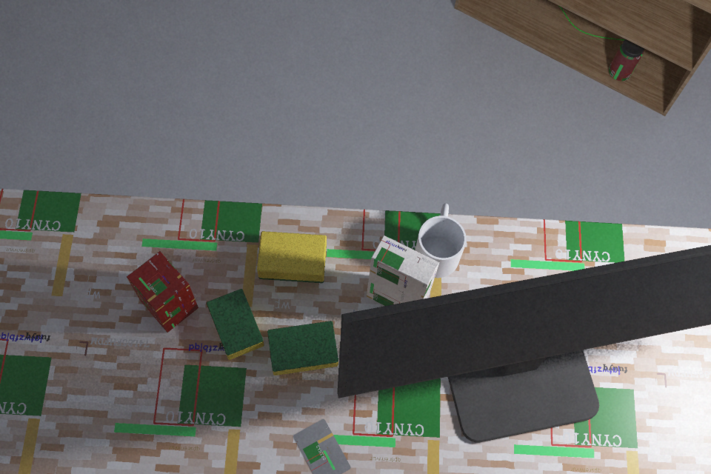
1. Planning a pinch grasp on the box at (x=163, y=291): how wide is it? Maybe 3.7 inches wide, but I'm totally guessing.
2.9 inches.
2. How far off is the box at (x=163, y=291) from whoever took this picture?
53.4 inches.
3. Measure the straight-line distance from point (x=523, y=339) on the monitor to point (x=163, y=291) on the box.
20.9 inches.
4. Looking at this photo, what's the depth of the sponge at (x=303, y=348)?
55.8 inches.
